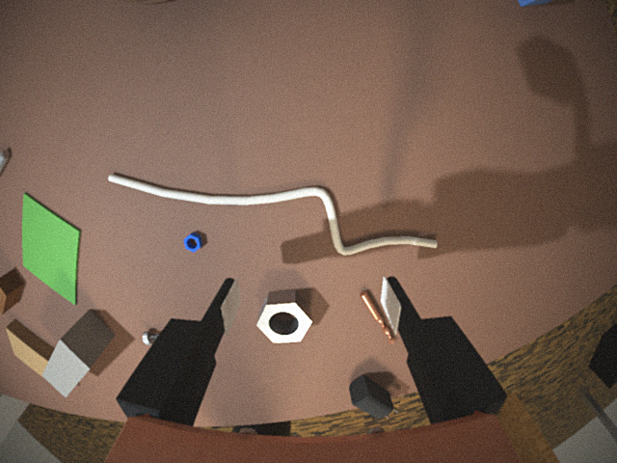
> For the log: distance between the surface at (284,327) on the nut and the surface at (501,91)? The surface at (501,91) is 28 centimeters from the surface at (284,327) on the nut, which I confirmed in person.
28 centimeters
